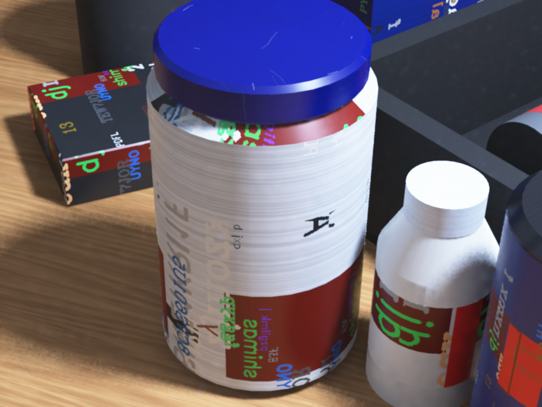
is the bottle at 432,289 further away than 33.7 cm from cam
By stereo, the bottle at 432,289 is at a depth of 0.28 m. No.
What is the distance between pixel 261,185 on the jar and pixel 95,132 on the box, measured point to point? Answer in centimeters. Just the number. 14.4
